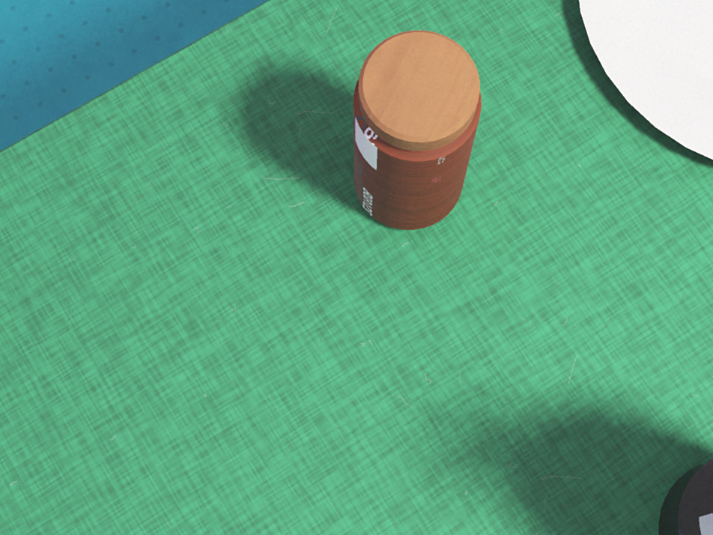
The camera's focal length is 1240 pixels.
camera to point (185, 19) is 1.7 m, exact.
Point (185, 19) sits 1.7 m from the camera.
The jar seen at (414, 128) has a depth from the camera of 0.565 m.
